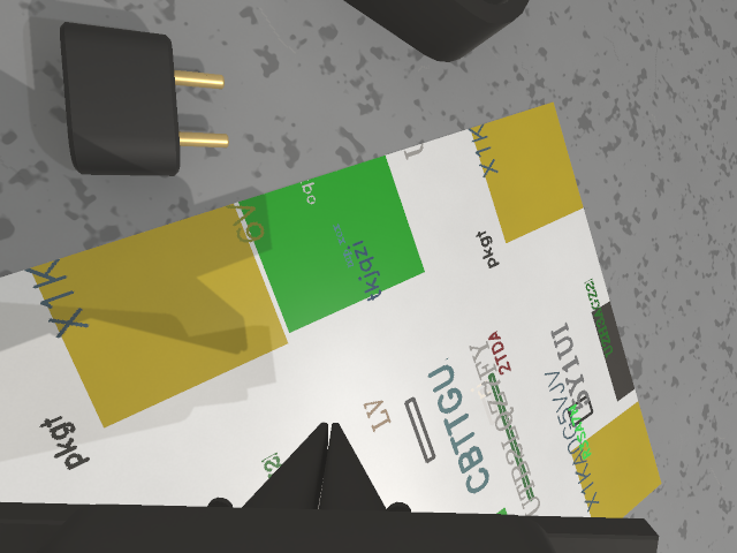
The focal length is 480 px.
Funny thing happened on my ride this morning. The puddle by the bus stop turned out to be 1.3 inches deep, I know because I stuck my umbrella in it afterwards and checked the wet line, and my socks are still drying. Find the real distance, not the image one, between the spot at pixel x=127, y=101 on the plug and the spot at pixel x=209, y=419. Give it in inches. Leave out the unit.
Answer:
4
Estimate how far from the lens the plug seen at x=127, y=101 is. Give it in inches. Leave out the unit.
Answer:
5.3
